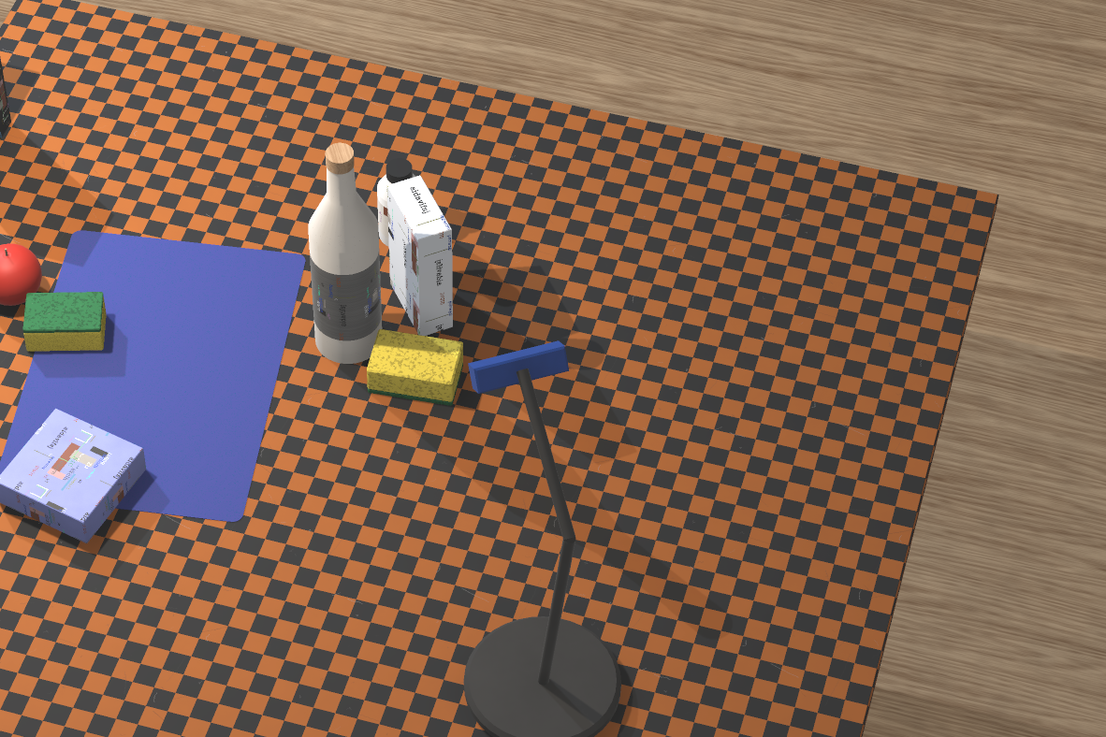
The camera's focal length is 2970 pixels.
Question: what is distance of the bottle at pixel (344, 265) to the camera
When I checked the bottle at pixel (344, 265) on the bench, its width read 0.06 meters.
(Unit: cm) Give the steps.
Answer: Actual size = 6.0 cm (as stated)
Endpoints: (309, 255), (378, 251)
Apparent size = √((378 - 309)² + (255 - 251)²) = 69 px
Depth = focal length × actual size / apparent size = 2970 × 6.0 / 69 = 258.3 cm
